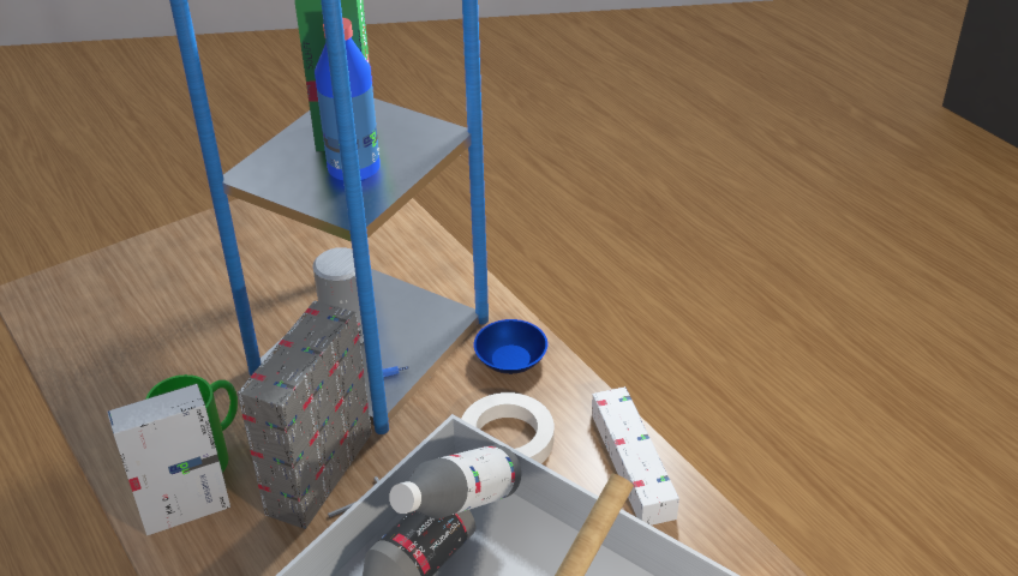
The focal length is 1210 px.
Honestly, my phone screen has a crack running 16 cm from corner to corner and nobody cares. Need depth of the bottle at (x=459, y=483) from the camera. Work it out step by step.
Actual span ~ 5.8 cm
Edge pixels: (447, 456), (463, 510)
Span in the image = sqrt((463 - 447)**2 + (510 - 456)**2) = 56 px
Depth = focal length * actual span / span in the image = 1210 * 5.8 / 56 = 125.3 cm
